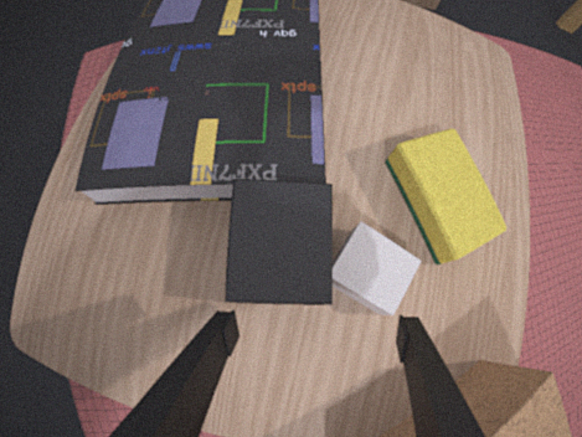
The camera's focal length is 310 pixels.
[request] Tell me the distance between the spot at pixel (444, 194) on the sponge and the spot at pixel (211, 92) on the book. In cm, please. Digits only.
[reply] 17.1
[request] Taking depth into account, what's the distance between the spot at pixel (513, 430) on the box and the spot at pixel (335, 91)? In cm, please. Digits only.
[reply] 26.5
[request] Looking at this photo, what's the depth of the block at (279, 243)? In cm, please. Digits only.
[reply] 15.8
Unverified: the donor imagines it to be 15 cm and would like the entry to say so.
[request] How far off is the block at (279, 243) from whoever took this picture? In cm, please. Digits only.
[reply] 15.8
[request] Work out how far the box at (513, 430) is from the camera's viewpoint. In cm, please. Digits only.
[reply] 10.1
